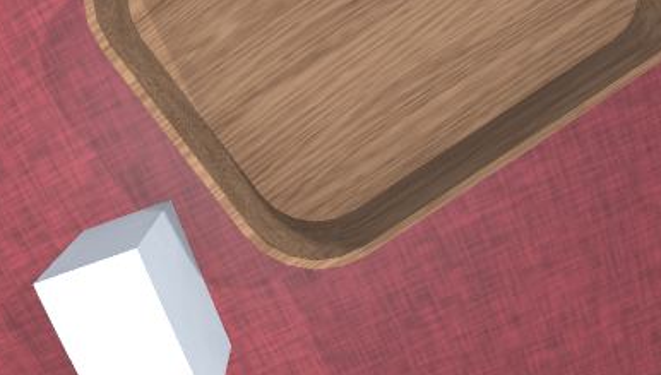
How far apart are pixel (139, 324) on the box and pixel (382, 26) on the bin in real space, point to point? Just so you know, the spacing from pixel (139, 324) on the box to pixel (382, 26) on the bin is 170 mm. 170 mm.
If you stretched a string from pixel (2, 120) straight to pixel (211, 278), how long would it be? Approx. 134 mm.
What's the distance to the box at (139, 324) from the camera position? Approx. 267 mm.
